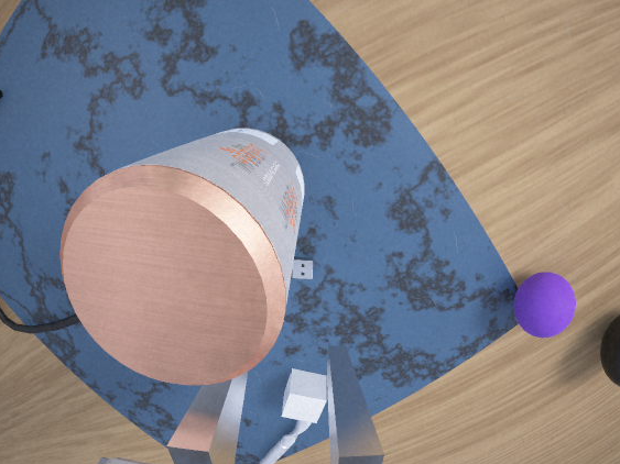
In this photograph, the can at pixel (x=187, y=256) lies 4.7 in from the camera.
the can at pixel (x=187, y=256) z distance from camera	4.7 in.
